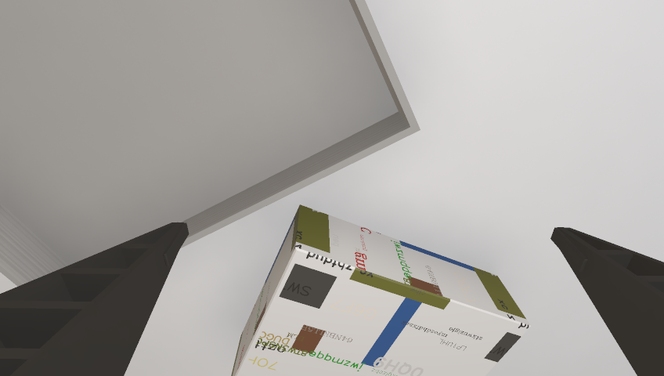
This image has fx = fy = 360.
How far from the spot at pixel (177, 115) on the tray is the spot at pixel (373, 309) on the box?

13.6 cm

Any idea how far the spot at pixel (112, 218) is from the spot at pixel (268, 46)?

12.8 cm

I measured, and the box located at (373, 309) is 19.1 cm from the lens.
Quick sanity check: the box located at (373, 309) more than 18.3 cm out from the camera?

yep

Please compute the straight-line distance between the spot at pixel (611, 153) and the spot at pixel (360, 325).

17.1 cm

